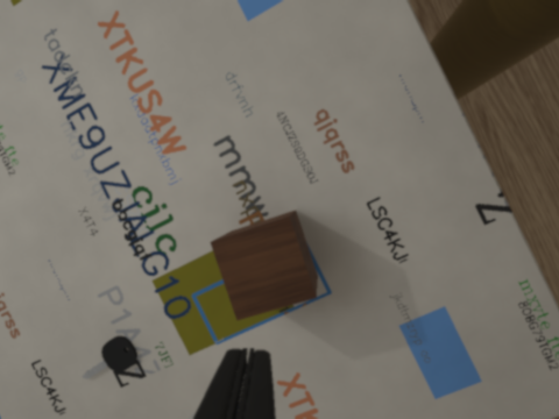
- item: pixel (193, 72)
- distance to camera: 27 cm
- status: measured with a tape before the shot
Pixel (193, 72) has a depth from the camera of 27 cm.
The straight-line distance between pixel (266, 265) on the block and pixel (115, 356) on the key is 16.7 cm.
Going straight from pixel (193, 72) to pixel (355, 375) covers 25.9 cm.
